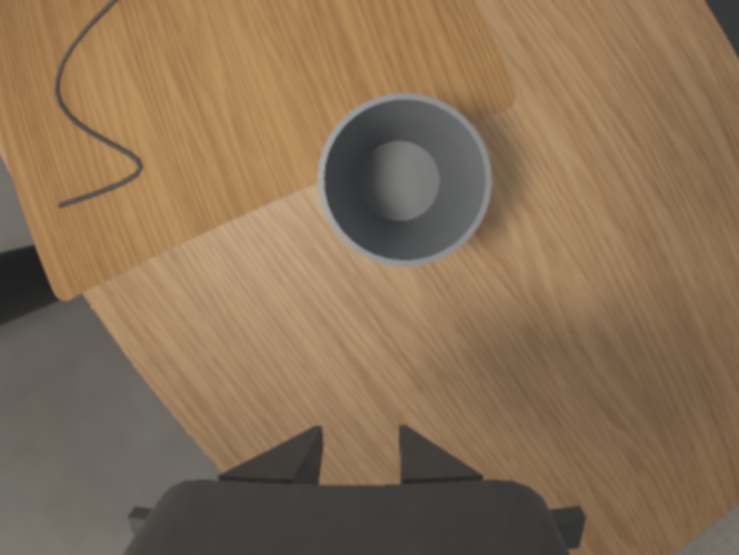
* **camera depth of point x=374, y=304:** 351 mm
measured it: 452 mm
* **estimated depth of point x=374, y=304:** 452 mm
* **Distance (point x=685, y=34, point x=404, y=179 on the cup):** 330 mm
